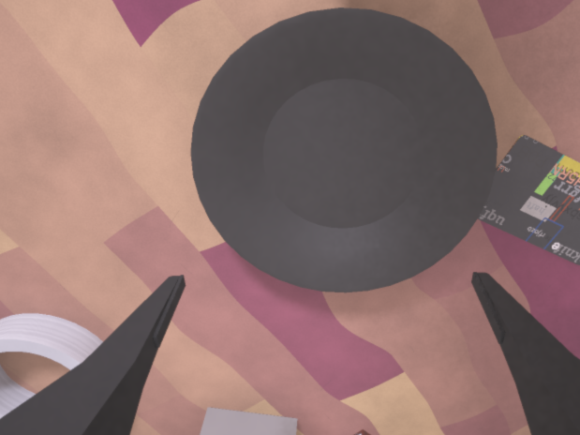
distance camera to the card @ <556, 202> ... 25.2cm
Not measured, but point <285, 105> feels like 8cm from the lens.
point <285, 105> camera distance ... 23.7cm
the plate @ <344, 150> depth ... 24.6cm
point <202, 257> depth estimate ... 29.3cm
